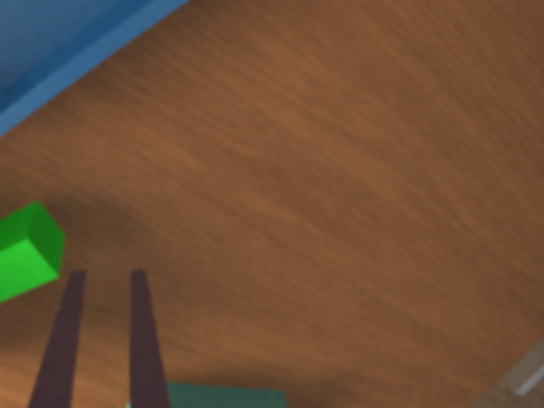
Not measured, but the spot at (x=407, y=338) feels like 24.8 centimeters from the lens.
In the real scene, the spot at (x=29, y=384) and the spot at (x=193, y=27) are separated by 22.6 centimeters, point to point.
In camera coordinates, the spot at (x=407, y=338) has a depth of 32.1 centimeters.
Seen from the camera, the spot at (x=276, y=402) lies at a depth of 30.2 centimeters.
